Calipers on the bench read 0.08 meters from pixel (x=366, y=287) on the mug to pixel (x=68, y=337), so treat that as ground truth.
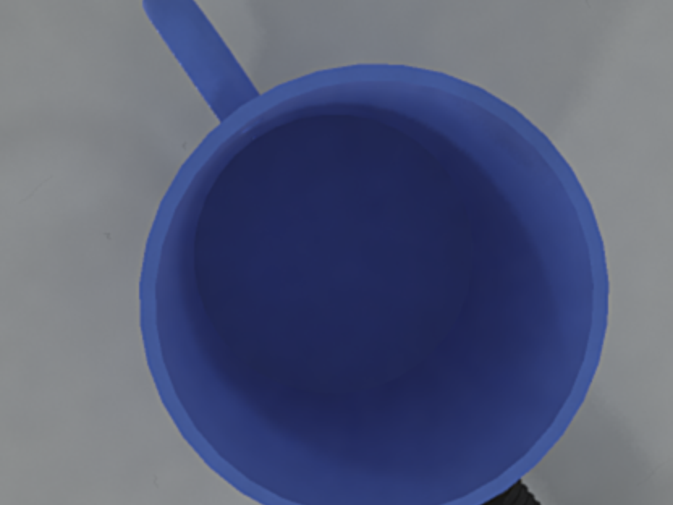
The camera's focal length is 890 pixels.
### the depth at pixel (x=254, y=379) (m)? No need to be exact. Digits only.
0.22

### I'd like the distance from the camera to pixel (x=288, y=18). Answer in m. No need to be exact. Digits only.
0.23

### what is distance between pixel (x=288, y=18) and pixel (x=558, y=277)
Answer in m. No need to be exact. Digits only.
0.11

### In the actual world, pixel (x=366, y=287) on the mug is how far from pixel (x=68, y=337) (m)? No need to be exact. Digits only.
0.08

